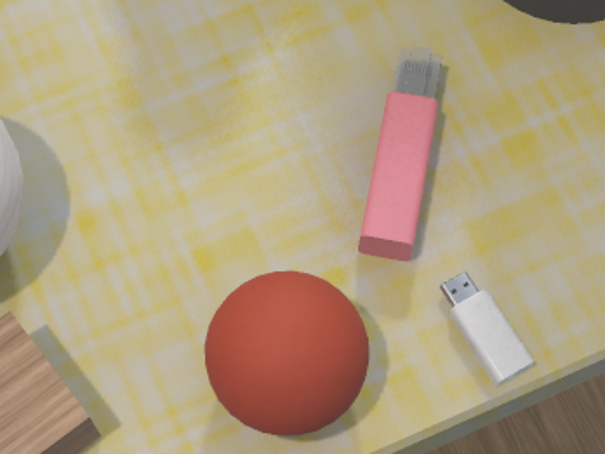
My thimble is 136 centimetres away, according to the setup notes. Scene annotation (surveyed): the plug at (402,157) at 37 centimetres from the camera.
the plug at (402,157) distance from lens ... 37 centimetres
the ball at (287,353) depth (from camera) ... 32 centimetres
